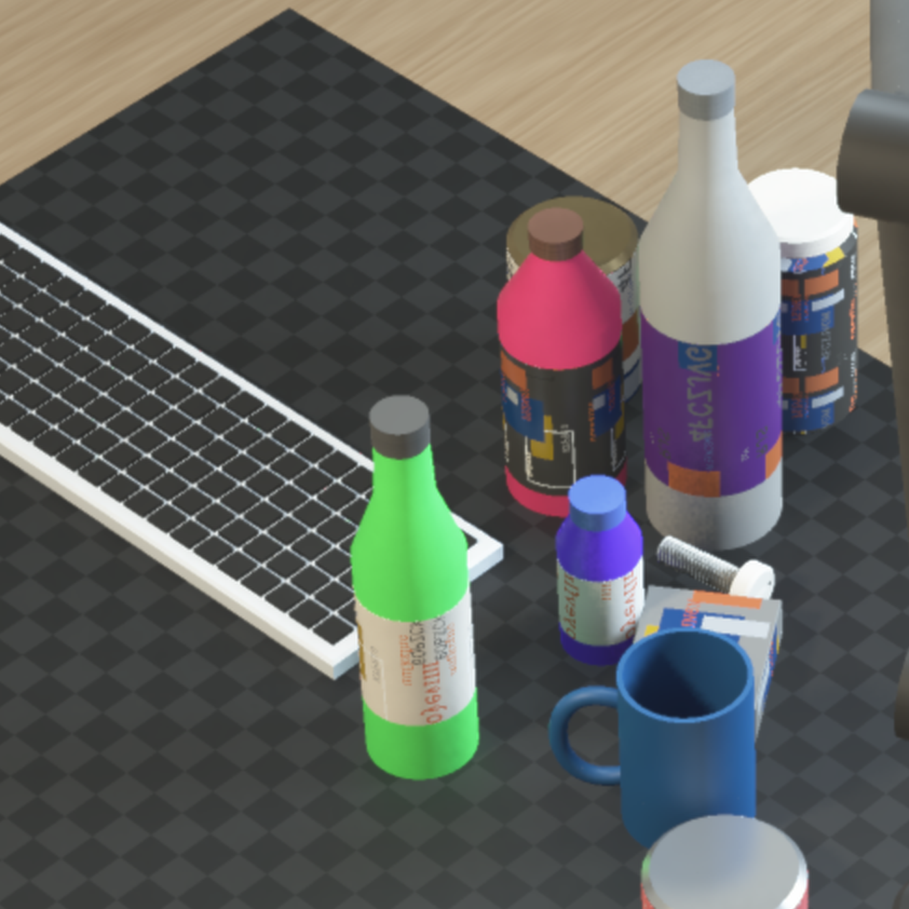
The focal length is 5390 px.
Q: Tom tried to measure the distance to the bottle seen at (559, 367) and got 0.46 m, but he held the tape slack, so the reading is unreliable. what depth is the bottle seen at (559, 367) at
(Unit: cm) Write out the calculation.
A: Real span: about 6.7 cm
Endpoints: (499, 364), (622, 359)
Apparent span = sqrt((622 - 499)^2 + (364 - 359)^2) = 123 px
Depth = focal length * real span / apparent span = 5390 * 6.7 / 123 = 293.6 cm
